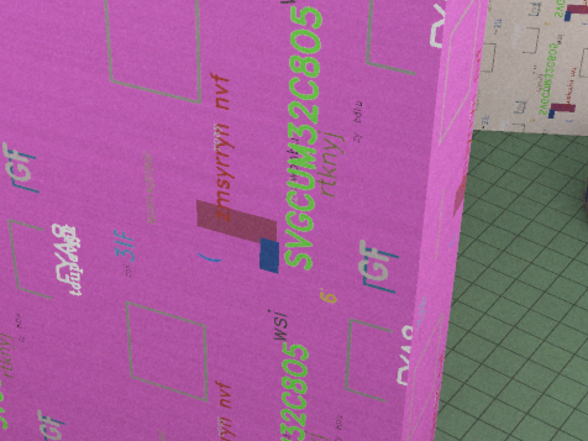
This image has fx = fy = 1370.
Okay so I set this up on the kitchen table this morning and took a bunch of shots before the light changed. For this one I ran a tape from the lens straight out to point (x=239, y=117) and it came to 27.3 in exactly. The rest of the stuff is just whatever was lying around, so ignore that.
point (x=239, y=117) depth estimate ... 27.3 in
